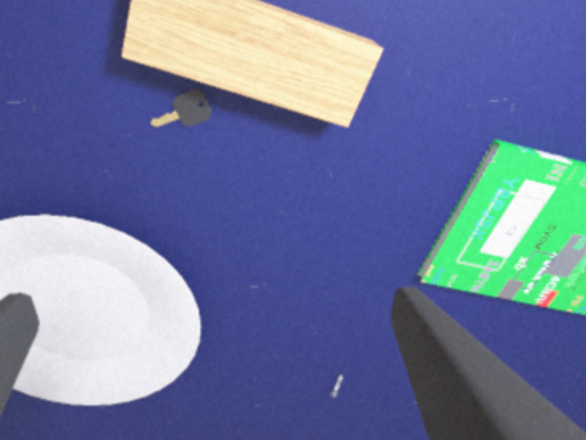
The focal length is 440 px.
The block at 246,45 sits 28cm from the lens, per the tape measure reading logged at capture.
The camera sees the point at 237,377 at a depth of 50cm.
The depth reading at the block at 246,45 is 28cm.
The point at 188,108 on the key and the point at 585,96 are 31cm apart.
